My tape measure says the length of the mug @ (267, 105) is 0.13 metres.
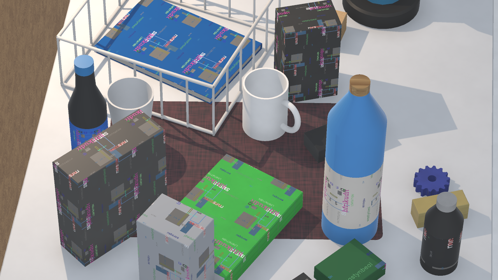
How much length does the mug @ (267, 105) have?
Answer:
It's 0.13 metres, as stated.
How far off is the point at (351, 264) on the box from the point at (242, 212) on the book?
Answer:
It comes to 0.21 metres.
